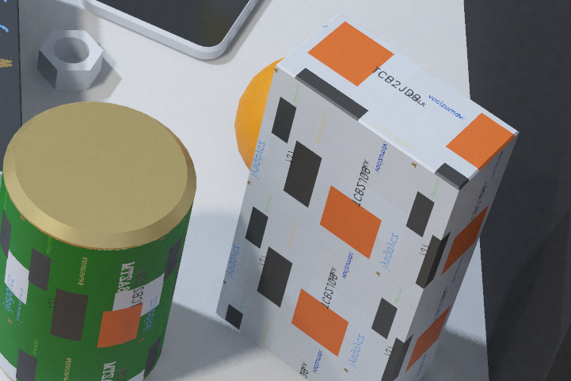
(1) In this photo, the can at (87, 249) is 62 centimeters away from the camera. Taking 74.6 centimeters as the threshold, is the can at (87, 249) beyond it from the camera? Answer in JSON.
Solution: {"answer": false}
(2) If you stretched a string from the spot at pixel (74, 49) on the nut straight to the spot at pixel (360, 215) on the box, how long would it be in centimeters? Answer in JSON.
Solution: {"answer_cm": 18.3}
